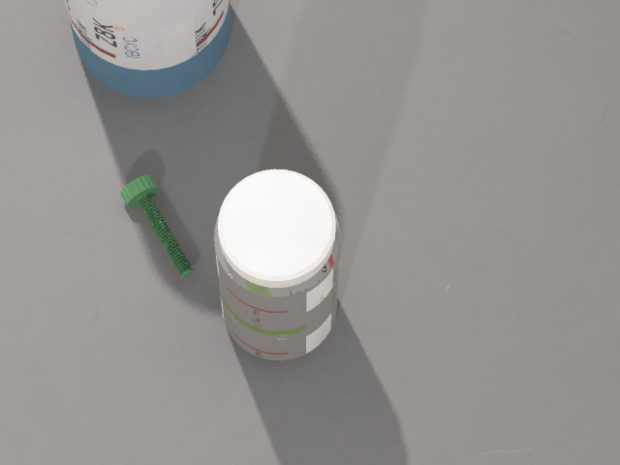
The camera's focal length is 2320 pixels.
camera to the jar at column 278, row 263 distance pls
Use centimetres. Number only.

109.3

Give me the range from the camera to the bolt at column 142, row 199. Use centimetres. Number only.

123.9

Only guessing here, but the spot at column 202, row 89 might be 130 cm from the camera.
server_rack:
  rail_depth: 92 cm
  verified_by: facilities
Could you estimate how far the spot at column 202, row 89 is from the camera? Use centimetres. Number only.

127.3

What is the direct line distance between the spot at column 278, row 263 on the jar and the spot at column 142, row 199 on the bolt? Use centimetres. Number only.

16.7

